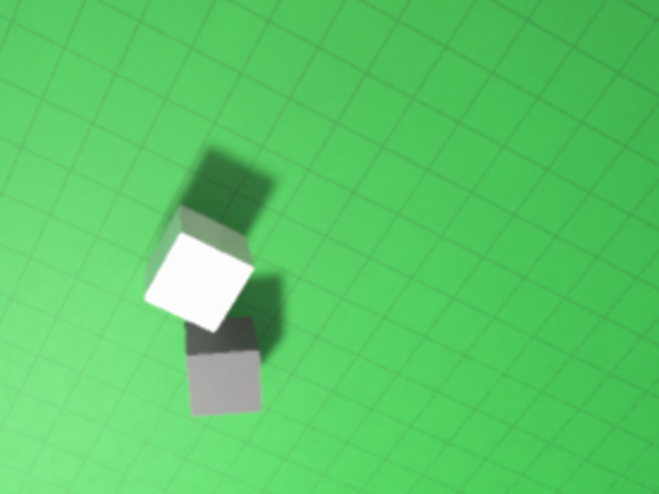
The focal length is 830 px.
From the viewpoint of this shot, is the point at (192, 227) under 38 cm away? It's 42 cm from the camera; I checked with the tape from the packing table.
nope
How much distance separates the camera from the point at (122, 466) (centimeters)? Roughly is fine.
50 cm from the camera.
